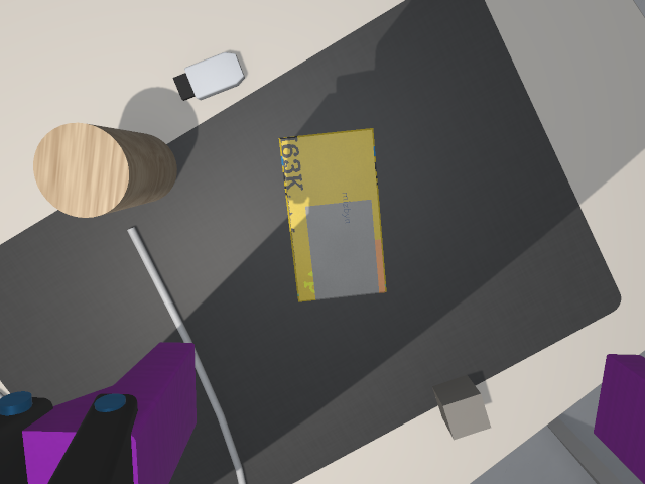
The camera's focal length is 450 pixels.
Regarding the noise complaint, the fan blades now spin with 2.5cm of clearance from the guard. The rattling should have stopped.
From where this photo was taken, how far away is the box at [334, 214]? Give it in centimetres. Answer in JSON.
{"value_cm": 21.3}

